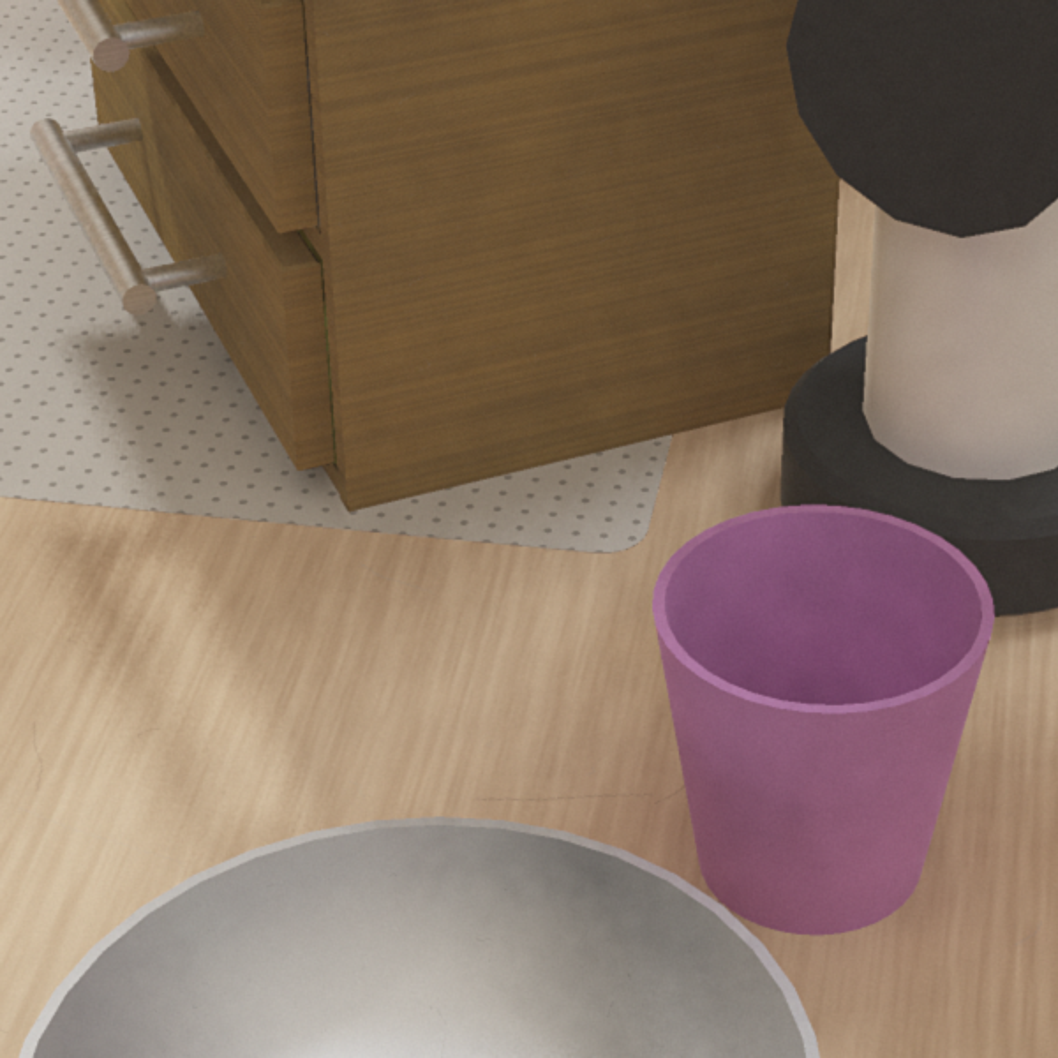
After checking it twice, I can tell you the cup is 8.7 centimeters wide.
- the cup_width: 8.7 centimeters
